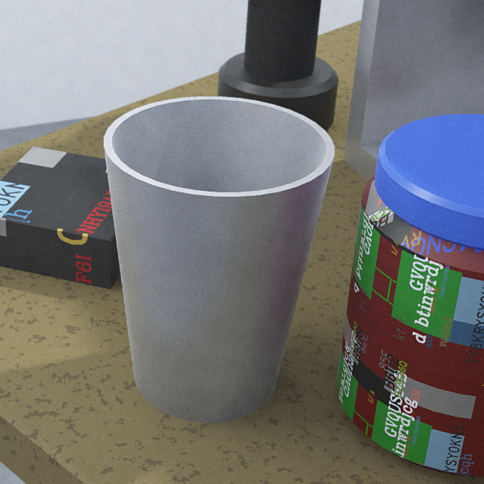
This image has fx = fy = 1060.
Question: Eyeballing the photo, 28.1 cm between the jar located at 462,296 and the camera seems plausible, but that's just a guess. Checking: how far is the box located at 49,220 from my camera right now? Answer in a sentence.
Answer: Seen from the camera, the box located at 49,220 lies at a depth of 49.8 cm.

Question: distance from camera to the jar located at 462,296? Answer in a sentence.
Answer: The z-distance from the camera to the jar located at 462,296 is 34.8 cm.

